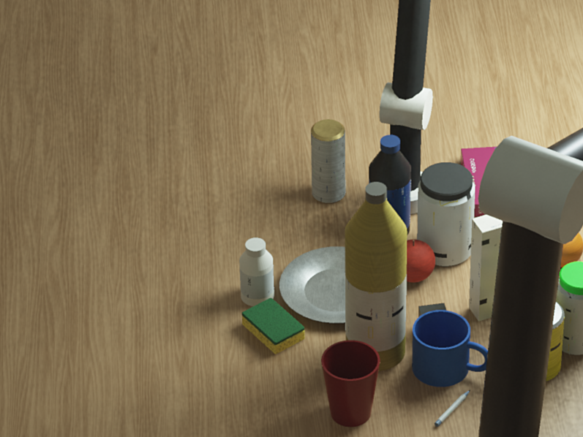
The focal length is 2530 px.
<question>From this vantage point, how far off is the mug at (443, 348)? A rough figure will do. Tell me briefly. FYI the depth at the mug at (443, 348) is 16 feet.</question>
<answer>Based on your figure, 16 feet.</answer>
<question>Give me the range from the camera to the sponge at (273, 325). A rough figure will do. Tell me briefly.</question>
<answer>That's 17 feet.</answer>
